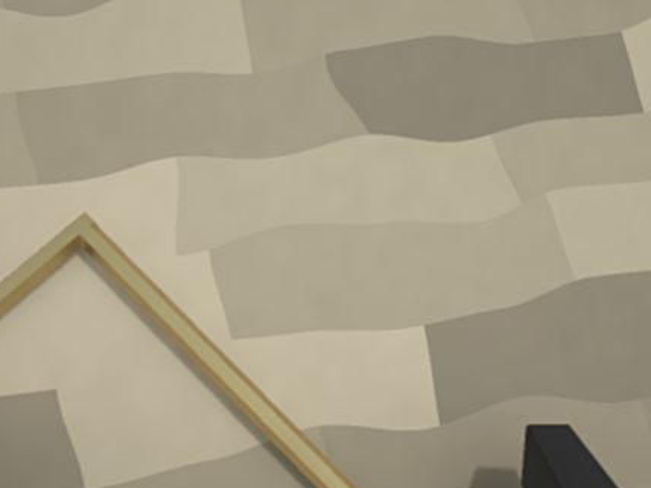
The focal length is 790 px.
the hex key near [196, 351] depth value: 0.148 m
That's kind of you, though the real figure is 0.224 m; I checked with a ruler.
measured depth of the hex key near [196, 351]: 0.224 m
